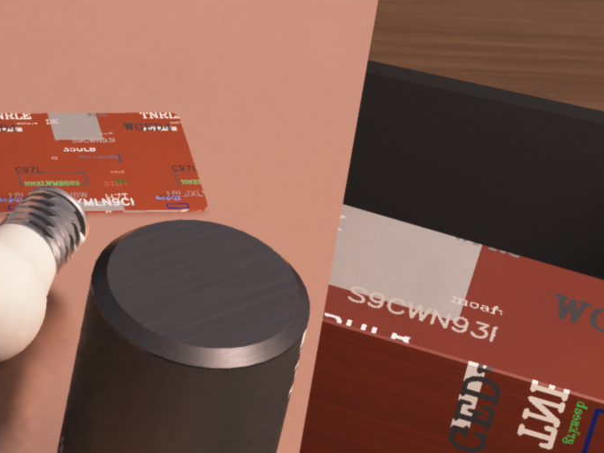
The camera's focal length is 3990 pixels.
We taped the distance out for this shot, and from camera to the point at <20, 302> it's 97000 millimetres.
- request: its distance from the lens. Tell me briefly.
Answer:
It looks closer to 1300 millimetres, so I'd double-check that 97000 millimetres.
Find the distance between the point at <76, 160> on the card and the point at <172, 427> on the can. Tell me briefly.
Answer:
Close to 252 millimetres.
